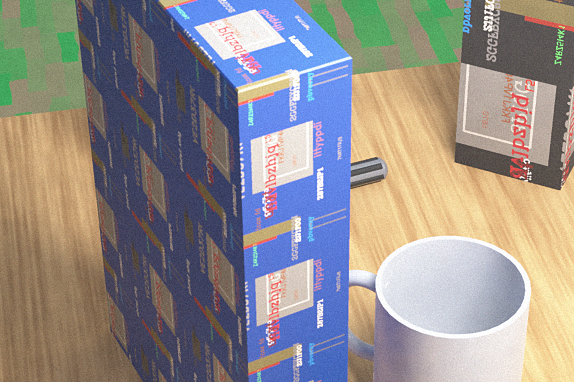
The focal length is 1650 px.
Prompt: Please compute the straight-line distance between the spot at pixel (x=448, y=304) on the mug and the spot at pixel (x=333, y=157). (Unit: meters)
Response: 0.268

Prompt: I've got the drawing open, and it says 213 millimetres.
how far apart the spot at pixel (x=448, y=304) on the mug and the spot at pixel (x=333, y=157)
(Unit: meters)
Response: 0.213

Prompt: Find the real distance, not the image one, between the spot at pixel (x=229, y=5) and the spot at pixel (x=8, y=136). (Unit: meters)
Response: 0.395

